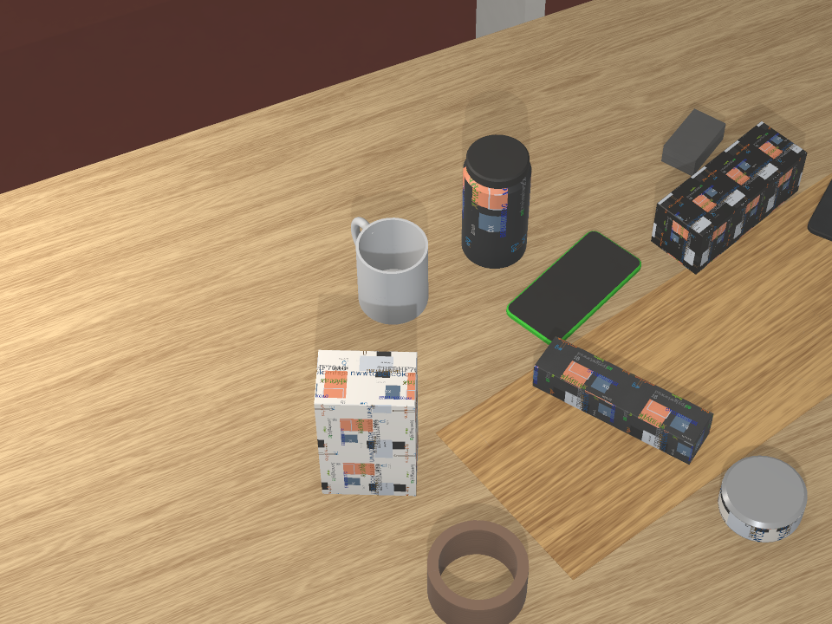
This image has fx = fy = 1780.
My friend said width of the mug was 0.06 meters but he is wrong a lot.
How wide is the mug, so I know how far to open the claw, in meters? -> about 0.07 meters
